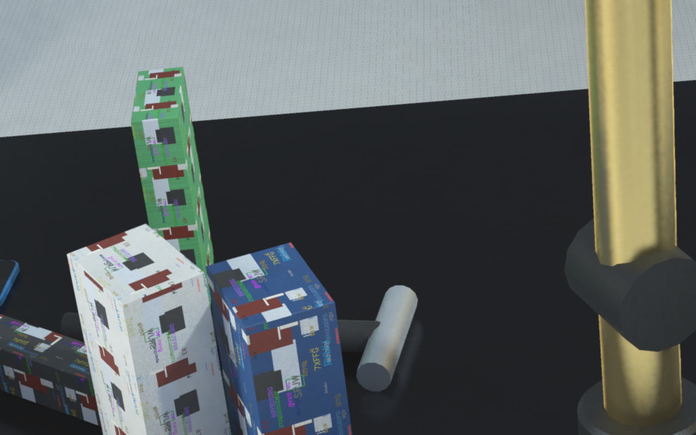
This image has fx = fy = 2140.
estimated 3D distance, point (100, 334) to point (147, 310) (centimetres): 7
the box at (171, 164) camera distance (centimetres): 169
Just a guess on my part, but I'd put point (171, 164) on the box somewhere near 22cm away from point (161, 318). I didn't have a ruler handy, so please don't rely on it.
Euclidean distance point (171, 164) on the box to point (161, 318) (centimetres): 24
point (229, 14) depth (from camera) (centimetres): 383
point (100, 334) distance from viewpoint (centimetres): 152
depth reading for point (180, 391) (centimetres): 151
